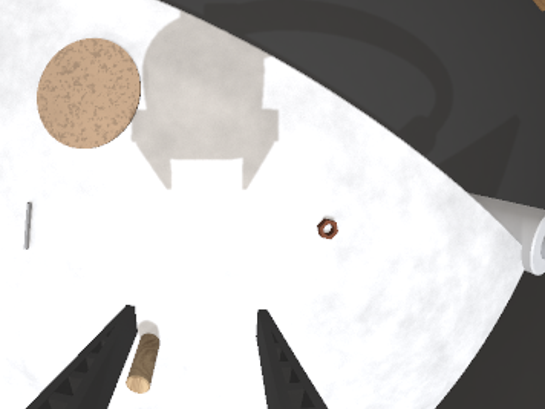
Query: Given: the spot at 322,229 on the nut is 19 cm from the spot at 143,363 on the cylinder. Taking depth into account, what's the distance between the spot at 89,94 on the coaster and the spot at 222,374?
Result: 29.5 cm
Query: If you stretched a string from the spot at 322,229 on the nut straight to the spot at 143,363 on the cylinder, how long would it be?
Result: 19 cm
